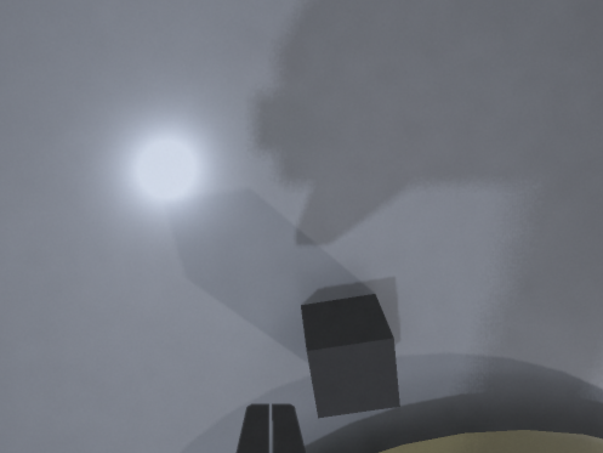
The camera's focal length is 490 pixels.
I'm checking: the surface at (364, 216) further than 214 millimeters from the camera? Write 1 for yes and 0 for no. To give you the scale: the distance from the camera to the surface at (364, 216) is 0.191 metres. 0
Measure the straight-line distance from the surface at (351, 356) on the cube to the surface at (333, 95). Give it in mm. approximately 94 millimeters
